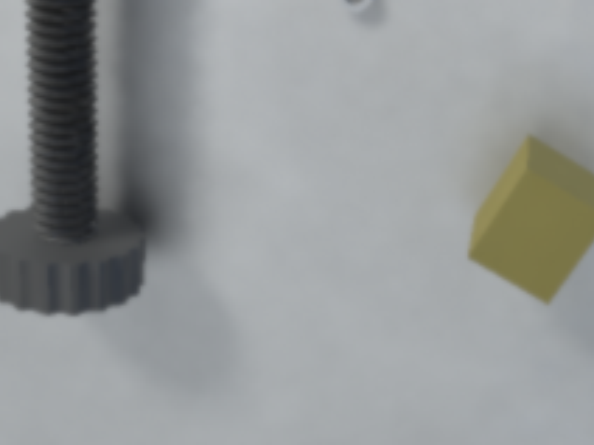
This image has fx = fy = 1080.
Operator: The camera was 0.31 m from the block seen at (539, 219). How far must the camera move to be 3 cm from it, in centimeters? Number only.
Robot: 28
